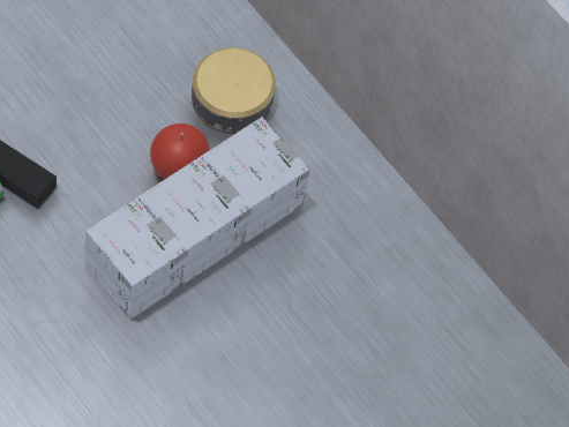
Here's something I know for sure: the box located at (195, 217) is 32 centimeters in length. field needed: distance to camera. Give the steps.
Real size = 32.0 cm (given)
Endpoints: (98, 281), (293, 152)
Size in pixels = √((293 - 98)² + (281 - 152)²) = 234 px
Focal length ≈ 2060 px
Depth = focal length × real size / size in pixels = 2060 × 32.0 / 234 = 281.7 cm
